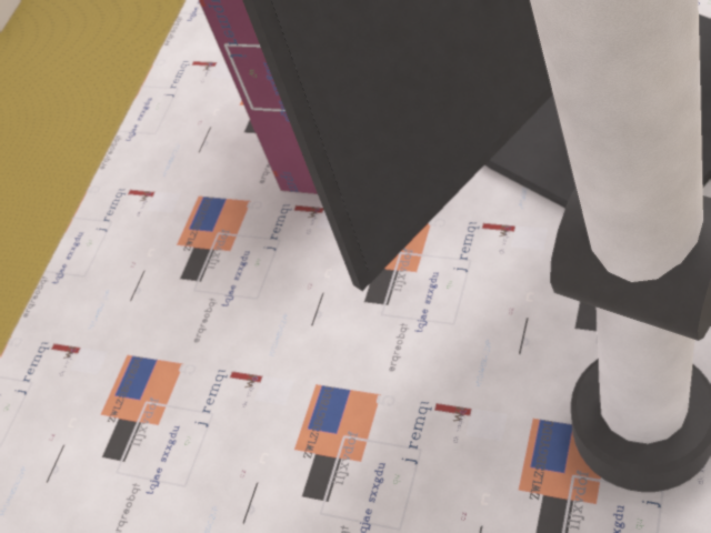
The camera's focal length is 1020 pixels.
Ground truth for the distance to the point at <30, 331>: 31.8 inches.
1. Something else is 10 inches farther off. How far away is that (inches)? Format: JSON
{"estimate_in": 41.8}
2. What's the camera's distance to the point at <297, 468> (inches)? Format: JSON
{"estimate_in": 27.1}
